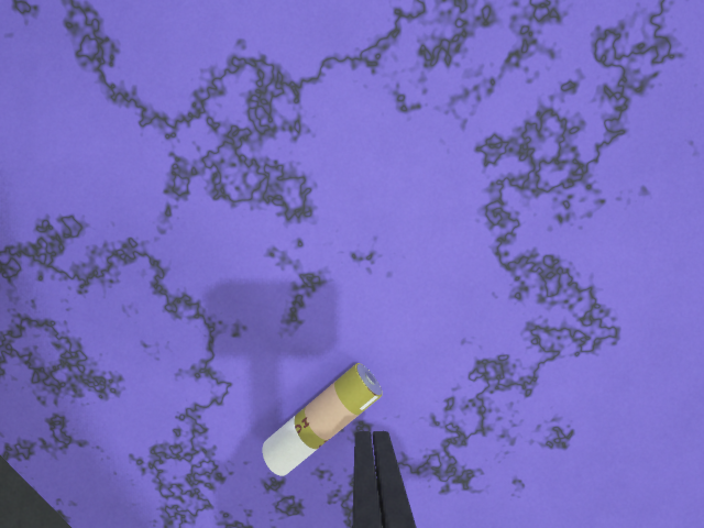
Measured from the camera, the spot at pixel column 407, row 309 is 18 cm away.
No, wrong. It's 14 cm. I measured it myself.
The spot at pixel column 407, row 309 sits 14 cm from the camera.
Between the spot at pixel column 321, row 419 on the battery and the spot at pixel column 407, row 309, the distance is 5 cm.
